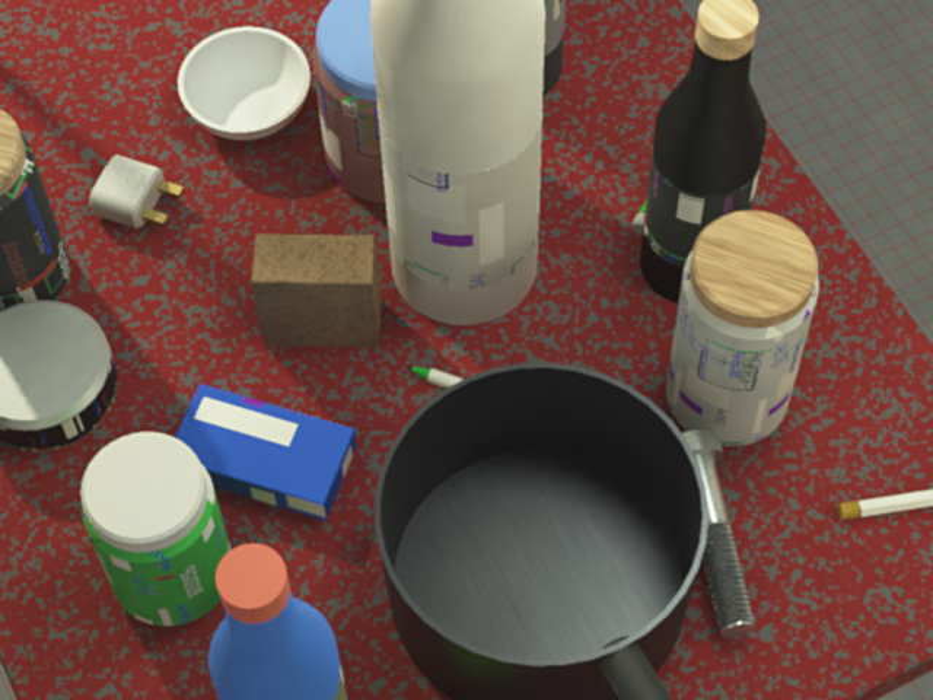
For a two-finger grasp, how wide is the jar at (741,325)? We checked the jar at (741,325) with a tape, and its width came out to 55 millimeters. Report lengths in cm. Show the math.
Real span = 5.5 cm (given)
Answer: 5.5 cm
